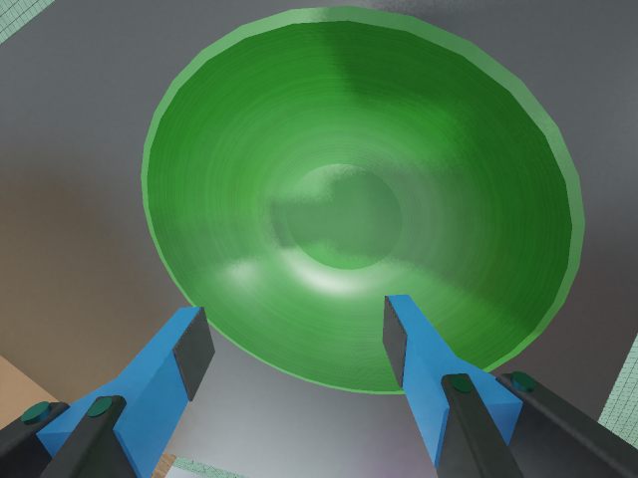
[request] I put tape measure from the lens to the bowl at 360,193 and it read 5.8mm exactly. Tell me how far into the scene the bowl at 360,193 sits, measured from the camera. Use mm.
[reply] About 146mm, going by the photo. Is 5.8mm a typo?
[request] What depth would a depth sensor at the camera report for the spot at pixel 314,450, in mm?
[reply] I'd say 372mm.
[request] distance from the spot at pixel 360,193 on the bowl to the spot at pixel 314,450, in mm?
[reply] 416mm or so.
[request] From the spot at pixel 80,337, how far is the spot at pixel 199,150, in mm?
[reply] Just about 466mm.
